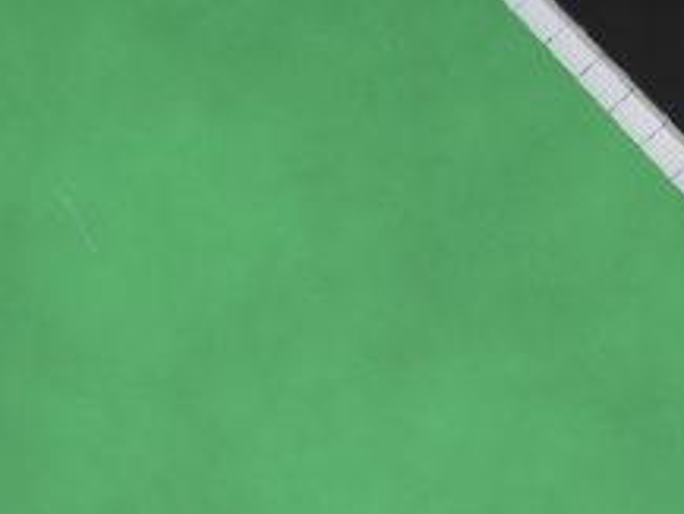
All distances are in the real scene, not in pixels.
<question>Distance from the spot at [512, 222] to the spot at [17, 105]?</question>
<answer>~11.9 cm</answer>
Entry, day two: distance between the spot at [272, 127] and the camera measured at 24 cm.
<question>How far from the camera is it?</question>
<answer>24 cm</answer>
